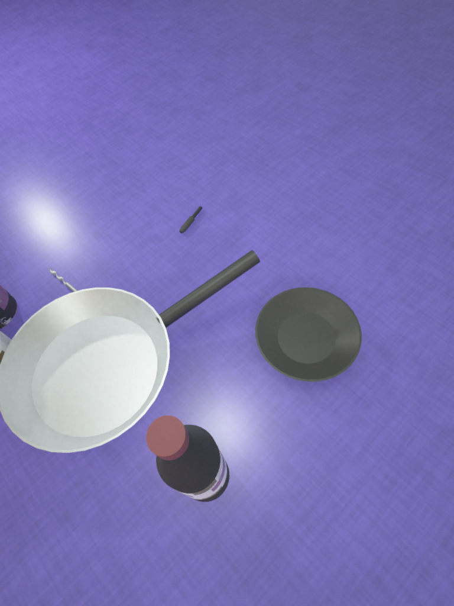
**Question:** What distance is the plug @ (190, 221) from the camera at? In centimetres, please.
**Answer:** Approximately 69.9 cm

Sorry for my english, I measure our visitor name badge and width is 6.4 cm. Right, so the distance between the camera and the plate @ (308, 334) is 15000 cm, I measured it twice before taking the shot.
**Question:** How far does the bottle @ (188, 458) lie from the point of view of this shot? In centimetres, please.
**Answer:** Approximately 32 cm

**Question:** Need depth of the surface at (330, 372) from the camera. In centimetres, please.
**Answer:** Approximately 52.6 cm

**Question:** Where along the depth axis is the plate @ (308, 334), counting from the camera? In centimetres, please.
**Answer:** I think there's been a mix-up: it looks like 57.3 cm, not 15000 cm.

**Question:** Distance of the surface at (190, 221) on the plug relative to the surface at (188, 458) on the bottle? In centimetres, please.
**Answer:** Approximately 46.9 cm

